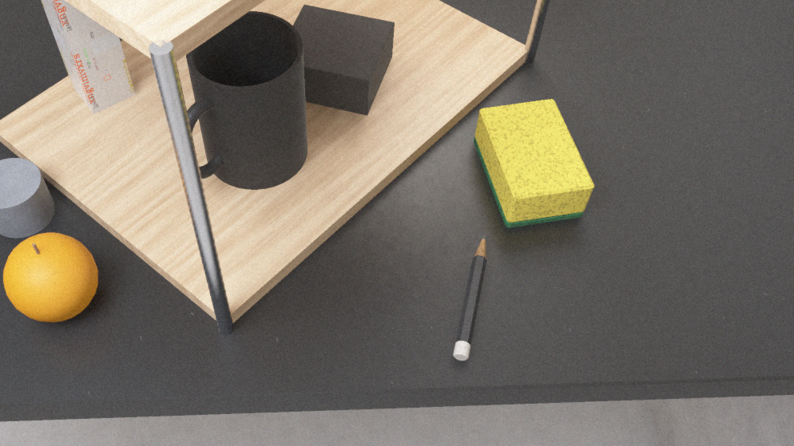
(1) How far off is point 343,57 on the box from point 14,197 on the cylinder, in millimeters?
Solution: Approx. 292 mm
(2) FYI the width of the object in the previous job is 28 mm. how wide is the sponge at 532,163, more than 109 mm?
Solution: No
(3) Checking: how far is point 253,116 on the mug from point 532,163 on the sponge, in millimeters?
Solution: Approx. 221 mm
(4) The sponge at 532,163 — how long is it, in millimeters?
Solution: Approx. 105 mm
